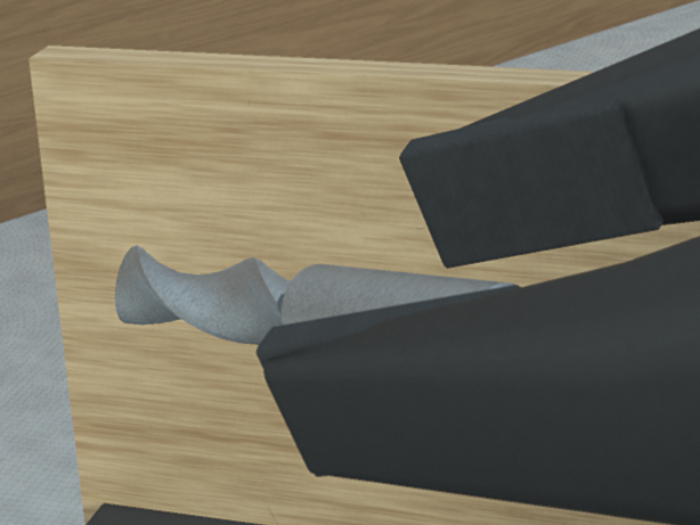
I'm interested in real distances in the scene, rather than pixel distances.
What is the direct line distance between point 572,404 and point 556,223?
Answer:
7.2 centimetres
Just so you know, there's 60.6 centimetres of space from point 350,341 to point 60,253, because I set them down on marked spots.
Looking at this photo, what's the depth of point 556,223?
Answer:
24.5 centimetres
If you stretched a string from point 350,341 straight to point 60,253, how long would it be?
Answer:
60.6 centimetres
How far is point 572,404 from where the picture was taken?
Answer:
17.6 centimetres
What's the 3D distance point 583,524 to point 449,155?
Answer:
54.4 centimetres
